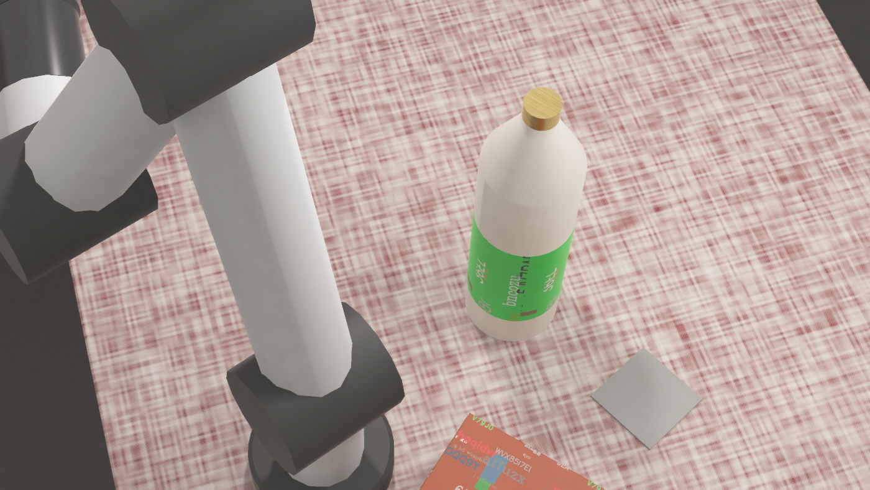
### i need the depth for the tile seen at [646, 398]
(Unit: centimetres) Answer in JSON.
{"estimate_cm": 128.5}

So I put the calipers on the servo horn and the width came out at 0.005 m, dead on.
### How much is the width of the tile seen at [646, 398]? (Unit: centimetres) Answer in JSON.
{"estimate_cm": 7.2}

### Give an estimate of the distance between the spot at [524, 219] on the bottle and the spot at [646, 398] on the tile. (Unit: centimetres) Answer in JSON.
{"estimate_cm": 25.3}

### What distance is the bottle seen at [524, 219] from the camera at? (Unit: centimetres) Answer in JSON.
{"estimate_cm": 113.3}

